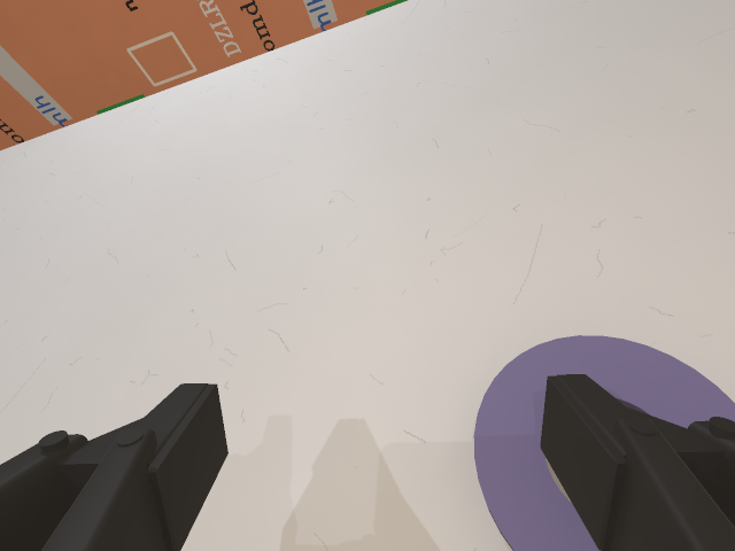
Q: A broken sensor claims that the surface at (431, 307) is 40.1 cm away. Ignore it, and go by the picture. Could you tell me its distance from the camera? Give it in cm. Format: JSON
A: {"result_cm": 16.5}
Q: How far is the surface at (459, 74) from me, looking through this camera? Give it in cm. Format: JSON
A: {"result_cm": 24.9}
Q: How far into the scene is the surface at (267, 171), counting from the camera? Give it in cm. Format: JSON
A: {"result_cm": 24.8}
